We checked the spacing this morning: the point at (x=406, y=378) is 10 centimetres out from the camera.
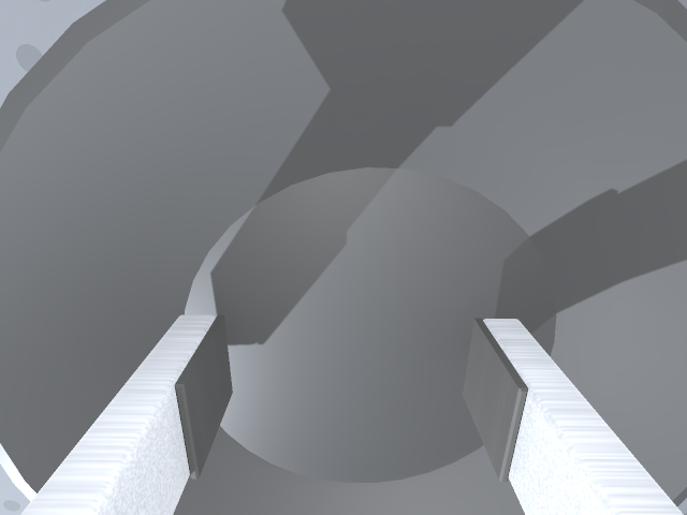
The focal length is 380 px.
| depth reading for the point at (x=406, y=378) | 10 centimetres |
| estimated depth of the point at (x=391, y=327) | 9 centimetres |
